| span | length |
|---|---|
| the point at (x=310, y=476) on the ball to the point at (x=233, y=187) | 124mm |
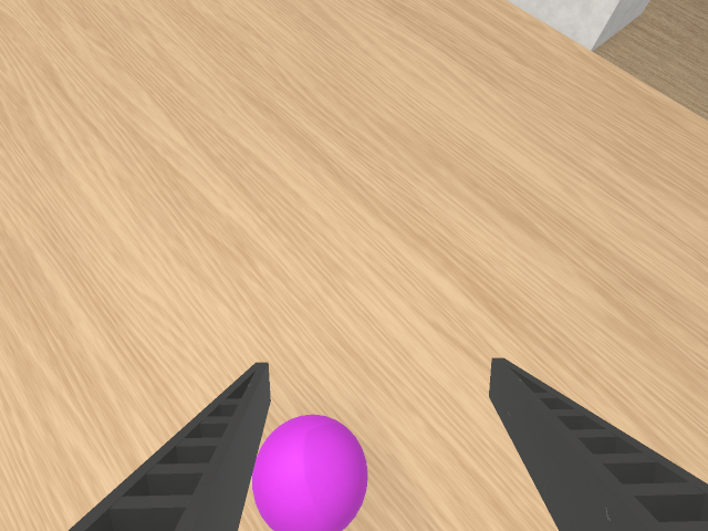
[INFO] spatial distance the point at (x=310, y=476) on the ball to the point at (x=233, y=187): 124mm.
